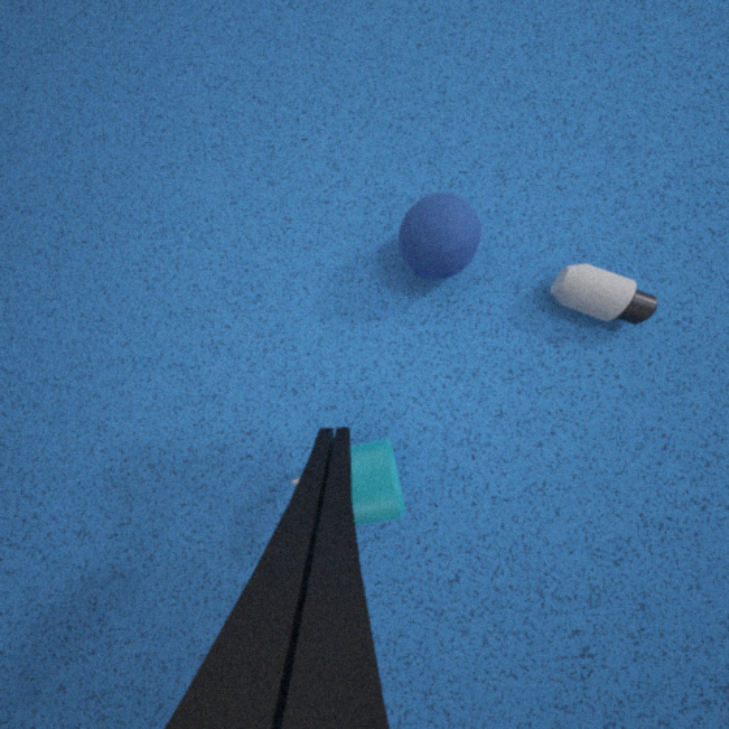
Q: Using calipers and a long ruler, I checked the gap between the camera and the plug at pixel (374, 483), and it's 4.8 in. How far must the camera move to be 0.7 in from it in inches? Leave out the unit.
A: 4.1
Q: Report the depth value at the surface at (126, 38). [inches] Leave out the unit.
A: 8.6
